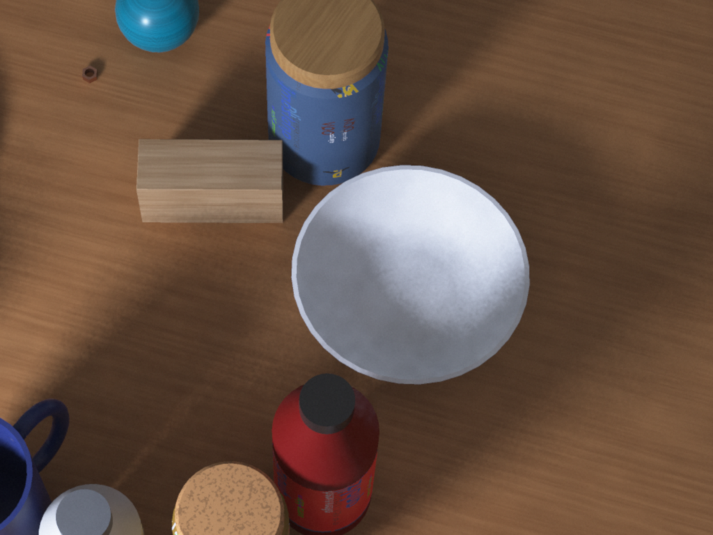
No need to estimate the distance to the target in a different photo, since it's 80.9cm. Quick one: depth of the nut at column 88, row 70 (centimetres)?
122.5
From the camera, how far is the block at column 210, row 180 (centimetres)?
114.2
